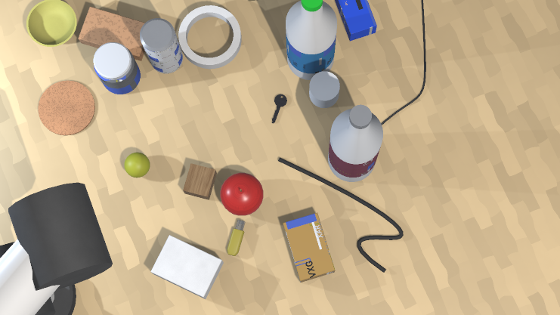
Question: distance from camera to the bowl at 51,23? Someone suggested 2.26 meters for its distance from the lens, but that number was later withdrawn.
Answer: The depth of the bowl at 51,23 is 1.97 meters.

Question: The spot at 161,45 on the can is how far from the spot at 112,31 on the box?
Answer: From the spot at 112,31 on the box to the spot at 161,45 on the can it is 0.15 meters.

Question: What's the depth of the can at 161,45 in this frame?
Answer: The camera is separated from the can at 161,45 by 1.82 meters.

